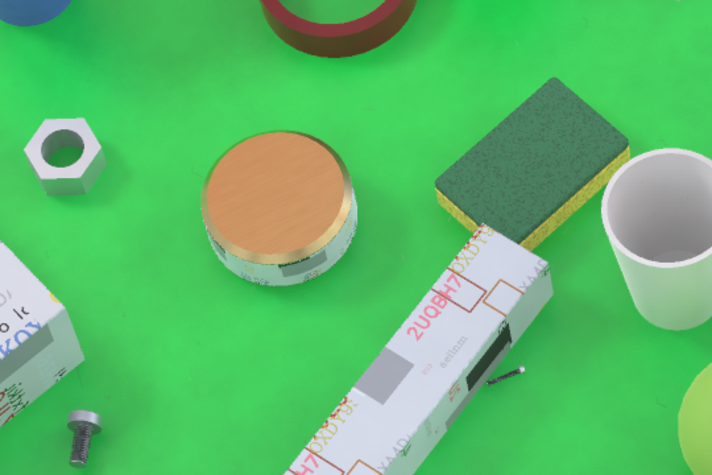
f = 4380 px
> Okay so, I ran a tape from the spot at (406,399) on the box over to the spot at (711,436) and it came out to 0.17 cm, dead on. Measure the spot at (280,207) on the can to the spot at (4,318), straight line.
0.17 meters
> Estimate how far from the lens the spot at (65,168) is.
2.47 meters
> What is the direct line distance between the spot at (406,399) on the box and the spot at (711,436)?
That 0.17 cm doesn't fit this picture. I'd estimate 0.17 meters.
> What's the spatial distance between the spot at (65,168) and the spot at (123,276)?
0.07 meters
